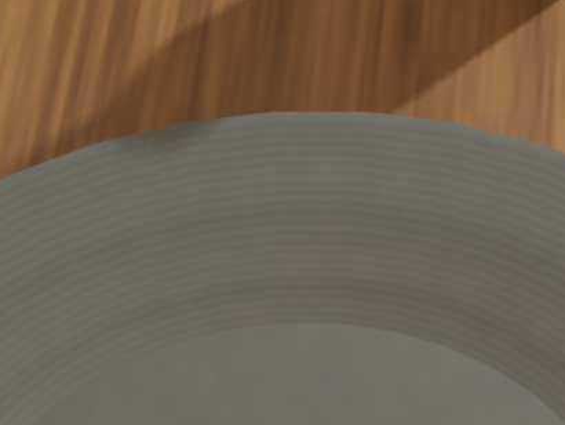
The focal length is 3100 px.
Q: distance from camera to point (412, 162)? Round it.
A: 26 inches
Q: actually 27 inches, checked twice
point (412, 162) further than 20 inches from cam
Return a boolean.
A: true
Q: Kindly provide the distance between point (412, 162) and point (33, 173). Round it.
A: 3 inches
